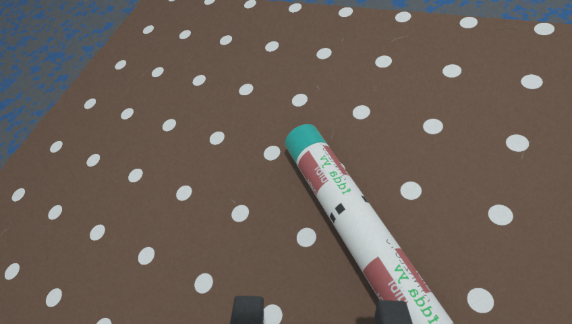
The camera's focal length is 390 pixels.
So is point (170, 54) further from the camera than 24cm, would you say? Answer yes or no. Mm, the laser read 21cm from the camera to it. no
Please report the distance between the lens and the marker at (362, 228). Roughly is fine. 12cm.
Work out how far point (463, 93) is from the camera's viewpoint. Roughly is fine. That's 15cm.
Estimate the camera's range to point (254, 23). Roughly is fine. The depth is 20cm.
